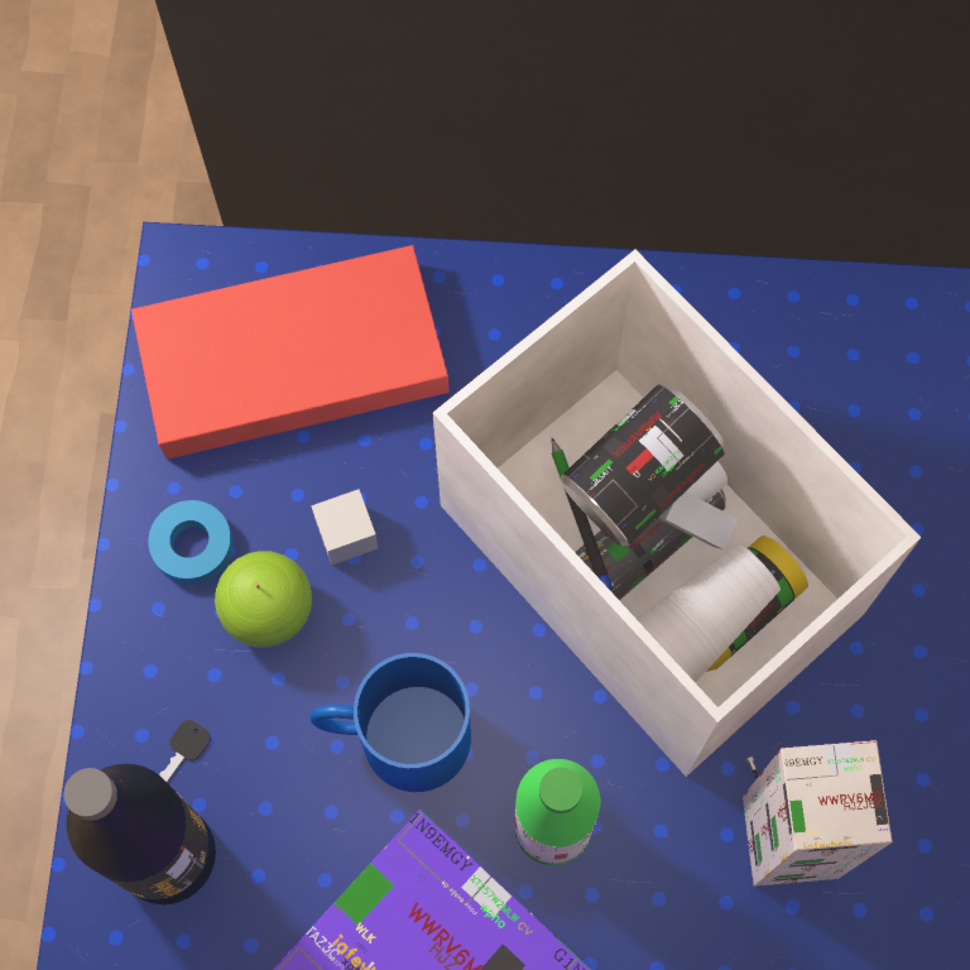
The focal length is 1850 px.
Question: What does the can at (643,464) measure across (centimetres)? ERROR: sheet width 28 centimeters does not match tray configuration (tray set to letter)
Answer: Maybe 7 cm.

